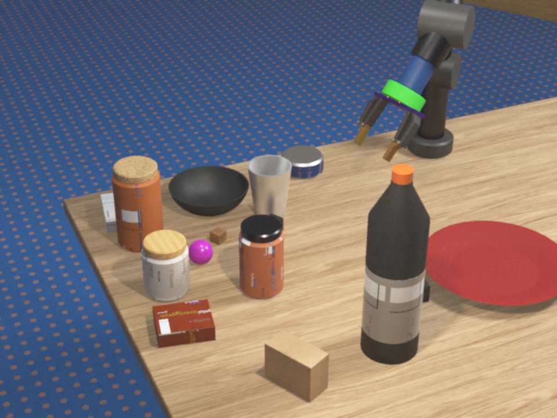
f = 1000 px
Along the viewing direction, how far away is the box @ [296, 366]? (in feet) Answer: 4.6
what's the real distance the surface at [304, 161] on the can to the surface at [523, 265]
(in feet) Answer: 1.6
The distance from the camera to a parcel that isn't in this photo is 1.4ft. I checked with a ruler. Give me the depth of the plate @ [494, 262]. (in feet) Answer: 5.6
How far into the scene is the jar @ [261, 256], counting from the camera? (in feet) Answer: 5.2
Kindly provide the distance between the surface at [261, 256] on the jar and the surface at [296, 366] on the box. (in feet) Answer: 0.8
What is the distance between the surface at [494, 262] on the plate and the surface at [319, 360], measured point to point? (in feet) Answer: 1.5
